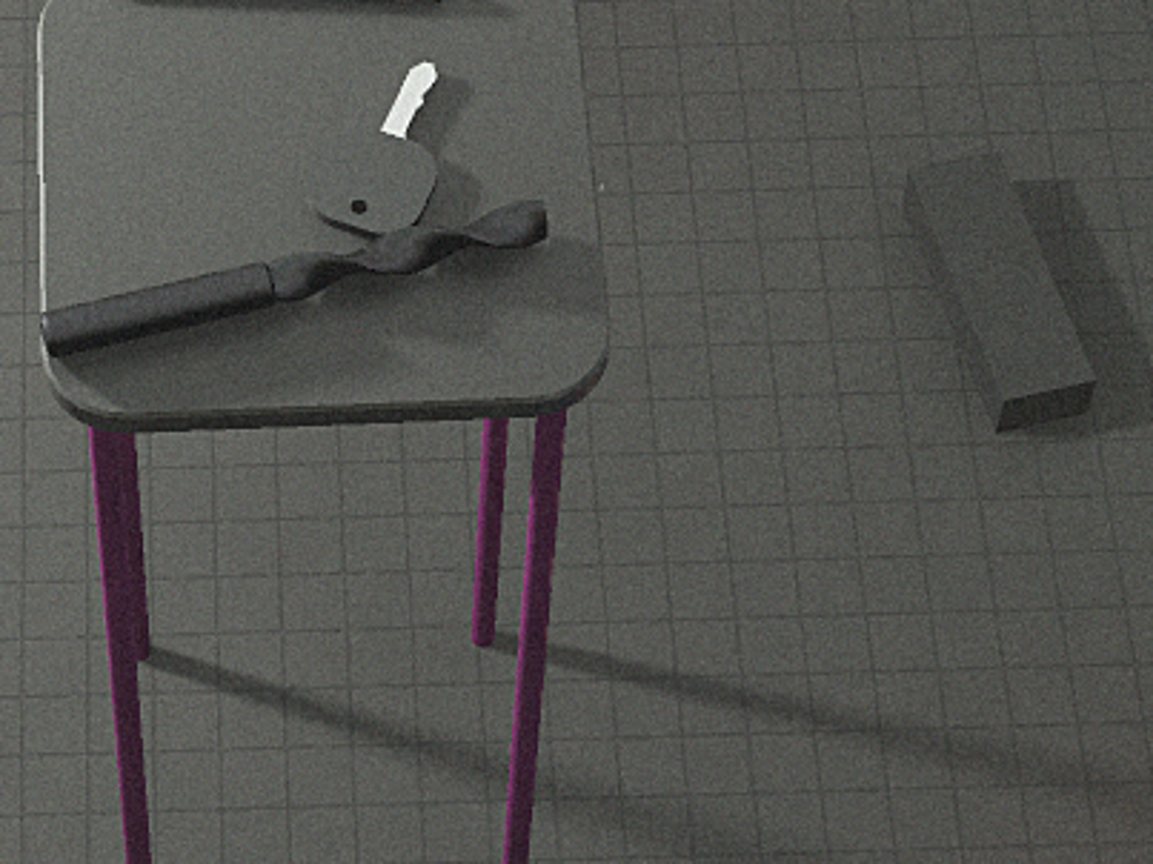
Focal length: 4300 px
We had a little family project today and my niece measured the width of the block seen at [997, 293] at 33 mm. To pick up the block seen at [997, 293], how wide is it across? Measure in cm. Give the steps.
True size = 3.3 cm (your figure)
No estimate is needed, so the answer is 3.3 cm.
